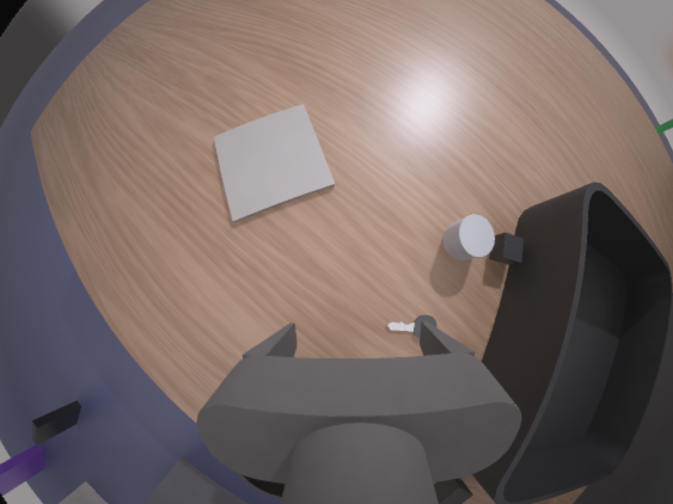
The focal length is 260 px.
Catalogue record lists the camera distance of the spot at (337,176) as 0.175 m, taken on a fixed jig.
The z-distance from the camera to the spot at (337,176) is 0.175 m.
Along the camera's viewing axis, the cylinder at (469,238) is 0.147 m out.
